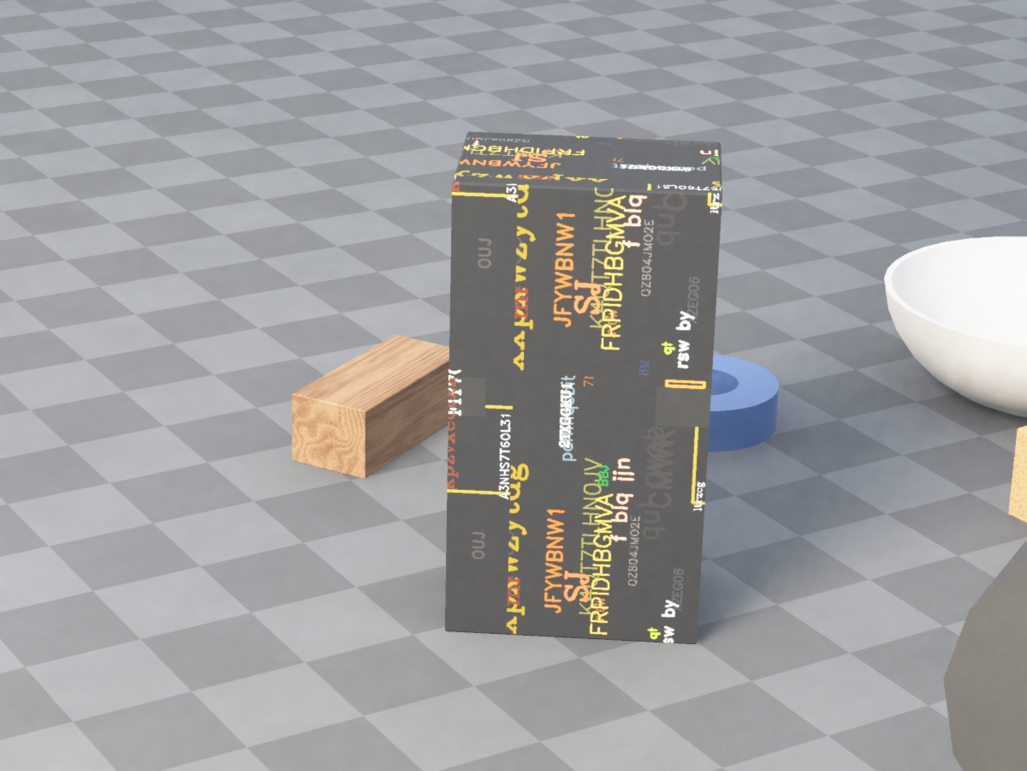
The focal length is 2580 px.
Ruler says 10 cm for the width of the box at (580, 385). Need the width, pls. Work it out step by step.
True size ≈ 10.0 cm (from the question)
Answer: 10.0 cm
